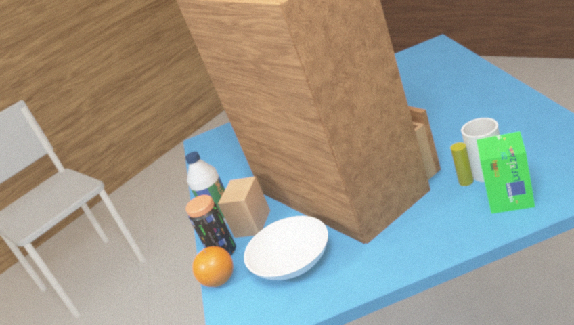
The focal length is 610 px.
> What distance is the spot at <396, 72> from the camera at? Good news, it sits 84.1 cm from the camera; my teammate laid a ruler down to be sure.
84.1 cm.
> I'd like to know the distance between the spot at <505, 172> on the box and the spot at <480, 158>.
Approx. 3.9 cm.
